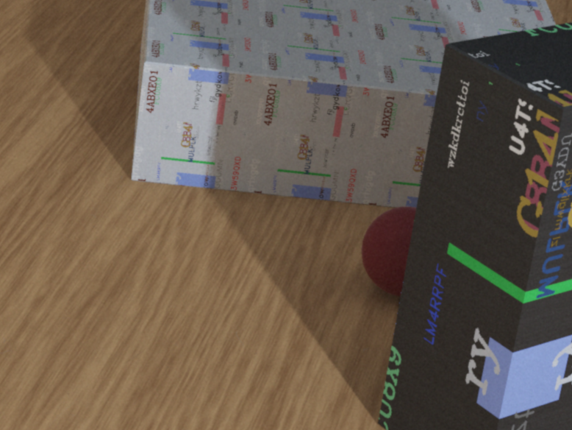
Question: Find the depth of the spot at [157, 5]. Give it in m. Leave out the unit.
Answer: 1.024

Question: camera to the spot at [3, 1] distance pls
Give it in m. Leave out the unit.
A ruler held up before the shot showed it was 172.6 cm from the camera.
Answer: 1.726

